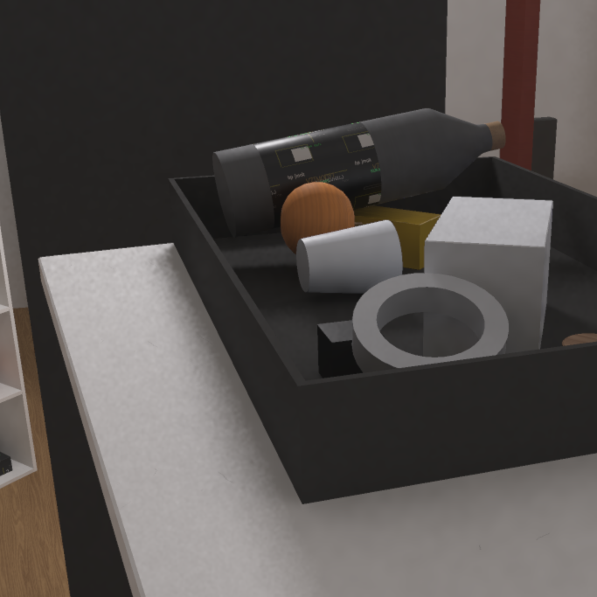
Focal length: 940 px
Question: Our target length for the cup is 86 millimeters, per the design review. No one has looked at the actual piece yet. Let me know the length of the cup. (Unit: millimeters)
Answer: ~95 millimeters

